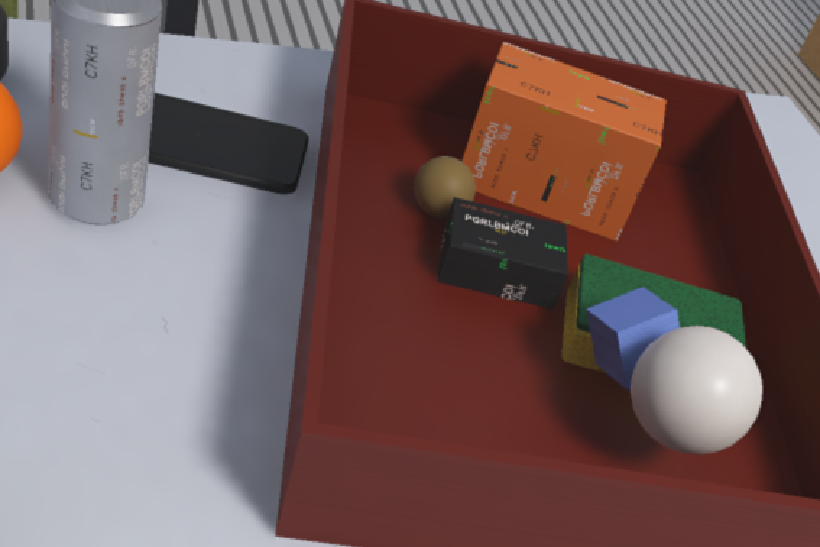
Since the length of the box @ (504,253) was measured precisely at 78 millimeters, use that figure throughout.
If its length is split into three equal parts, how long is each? 26 millimeters
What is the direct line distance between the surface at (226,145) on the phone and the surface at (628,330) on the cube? 296 millimeters
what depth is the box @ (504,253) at 661 millimeters
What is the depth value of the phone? 703 millimeters
